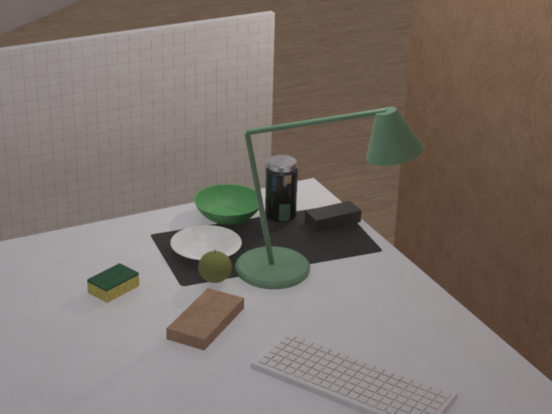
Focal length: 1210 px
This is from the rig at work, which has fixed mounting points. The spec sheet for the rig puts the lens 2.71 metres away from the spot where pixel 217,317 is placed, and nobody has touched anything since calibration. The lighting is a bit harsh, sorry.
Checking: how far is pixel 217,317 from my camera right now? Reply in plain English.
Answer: 2.71 metres.
